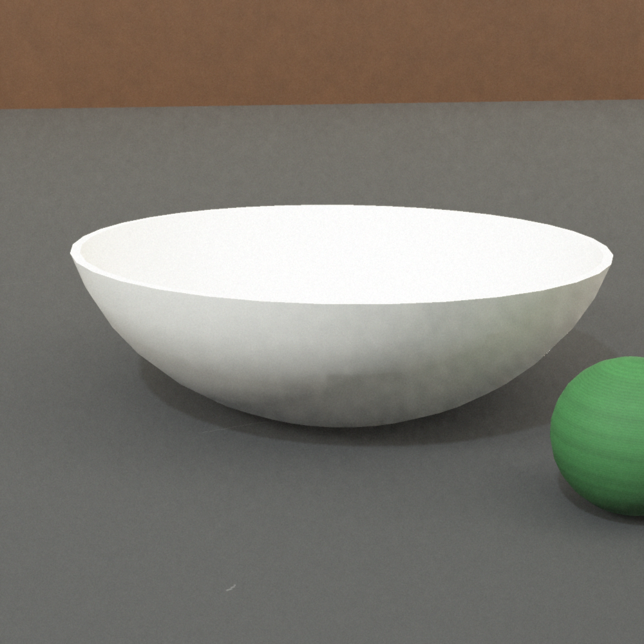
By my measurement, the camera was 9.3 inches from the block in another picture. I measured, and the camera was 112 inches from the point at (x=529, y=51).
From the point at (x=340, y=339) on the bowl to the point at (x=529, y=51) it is 112 inches.
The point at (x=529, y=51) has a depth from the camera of 112 inches.
